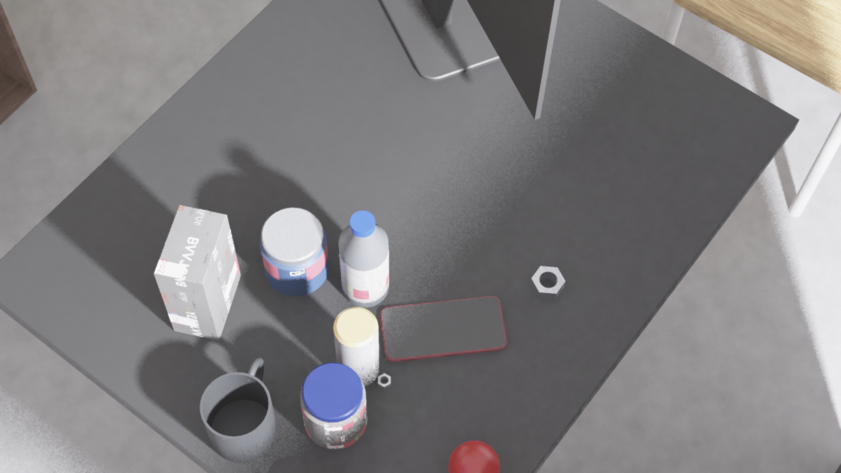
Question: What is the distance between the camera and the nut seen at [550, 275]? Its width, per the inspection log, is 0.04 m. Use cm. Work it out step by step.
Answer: True span ≈ 4.0 cm (from the question)
Opposite edges: (531, 281), (564, 284)
Span in pixels = √((564 − 531)² + (284 − 281)²) = 33 px
Focal length ≈ 1300 px
Distance = focal length × true span ÷ span in pixels = 1300 × 4.0 ÷ 33 = 157.6 cm
